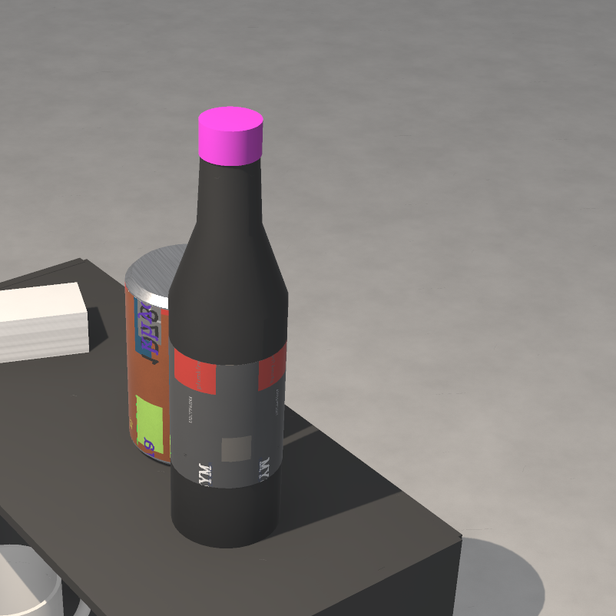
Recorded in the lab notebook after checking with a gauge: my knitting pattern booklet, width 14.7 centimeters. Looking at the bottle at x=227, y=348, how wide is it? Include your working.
Distance: about 71.3 cm
Opposite edges: (169, 327), (286, 327)
Apparent size = 286 - 169 = 117 px
Focal length: about 1440 px
Real size = distance * apparent size / focal length = 71.3 * 117 / 1440 = 5.8 cm
